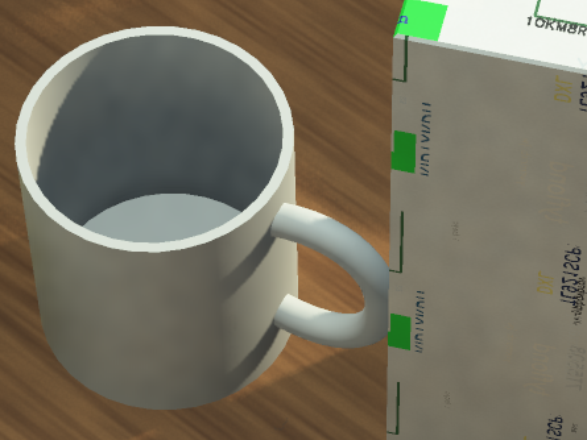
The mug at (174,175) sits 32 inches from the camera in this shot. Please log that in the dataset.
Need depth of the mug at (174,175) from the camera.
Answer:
That's 32 inches.
